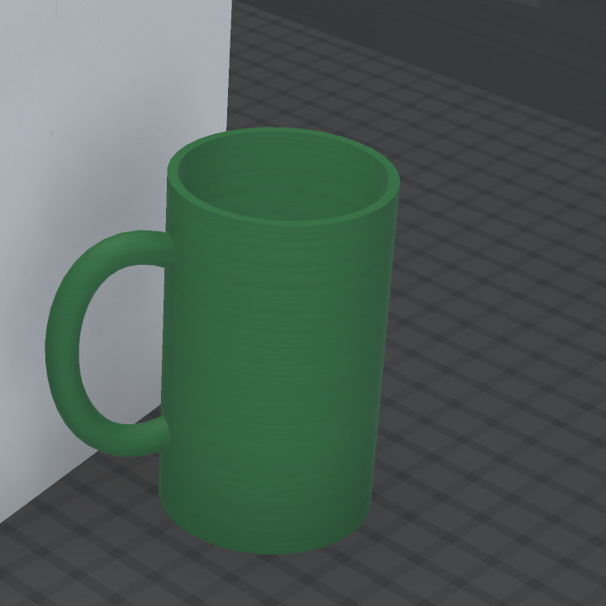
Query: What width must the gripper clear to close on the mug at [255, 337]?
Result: The true width of the mug at [255, 337] is 0.099 metres.
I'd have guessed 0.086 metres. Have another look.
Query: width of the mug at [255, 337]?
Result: The physical width of the mug at [255, 337] comes out to 0.099 metres.
